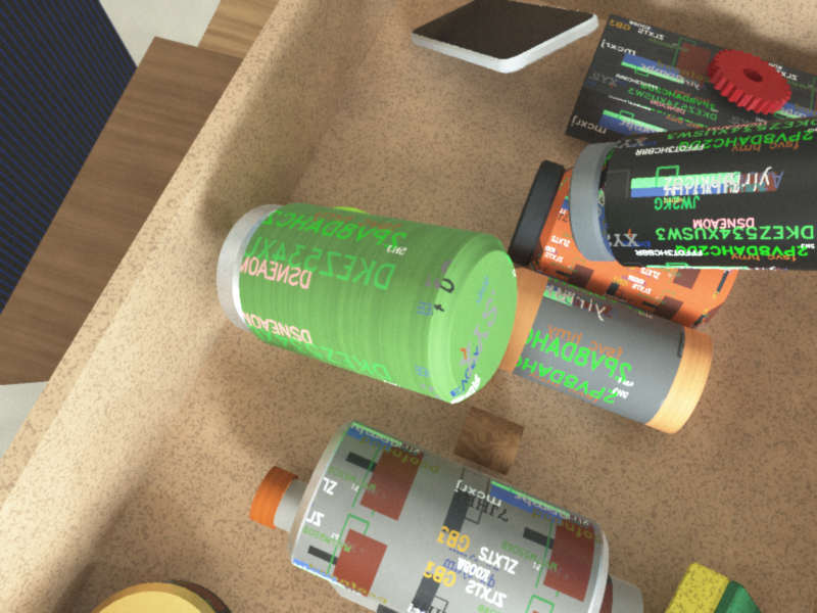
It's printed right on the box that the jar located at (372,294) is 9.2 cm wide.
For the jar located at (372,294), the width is 9.2 cm.
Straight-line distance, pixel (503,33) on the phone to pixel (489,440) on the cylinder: 34.9 cm.
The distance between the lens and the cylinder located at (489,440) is 50.1 cm.
